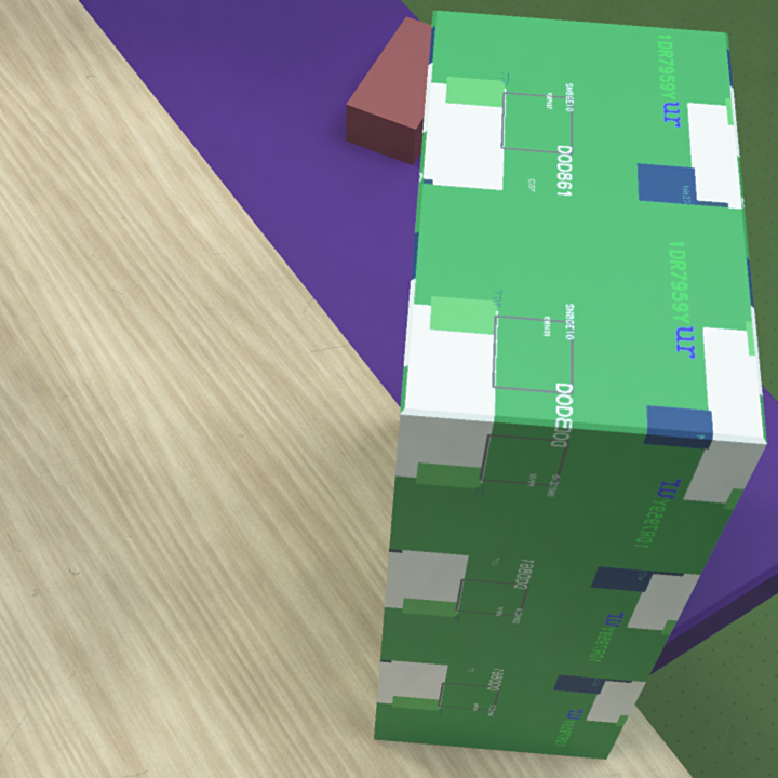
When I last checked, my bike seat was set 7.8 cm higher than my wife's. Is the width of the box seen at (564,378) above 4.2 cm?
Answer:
Yes.
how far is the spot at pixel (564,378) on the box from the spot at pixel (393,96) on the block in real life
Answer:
About 26.2 cm apart.
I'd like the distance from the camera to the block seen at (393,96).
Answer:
The camera is 47.5 cm from the block seen at (393,96).
